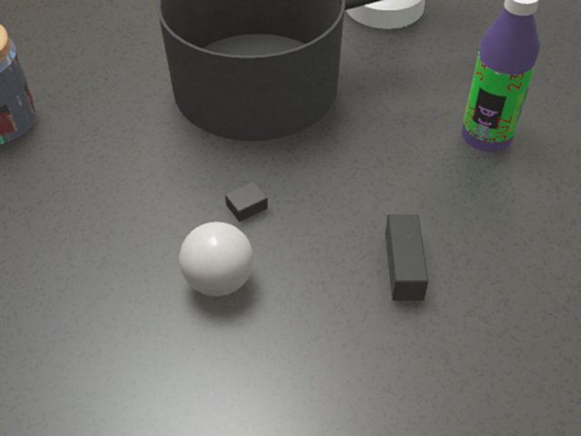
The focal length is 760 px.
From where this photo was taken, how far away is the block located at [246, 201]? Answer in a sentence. The distance from the camera to the block located at [246, 201] is 0.757 m.
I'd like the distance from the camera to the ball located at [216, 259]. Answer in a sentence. The range from the camera to the ball located at [216, 259] is 0.657 m.
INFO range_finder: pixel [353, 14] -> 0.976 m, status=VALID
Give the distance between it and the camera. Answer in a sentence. Pixel [353, 14] sits 0.976 m from the camera.
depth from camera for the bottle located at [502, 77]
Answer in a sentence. The distance from the camera to the bottle located at [502, 77] is 0.751 m.
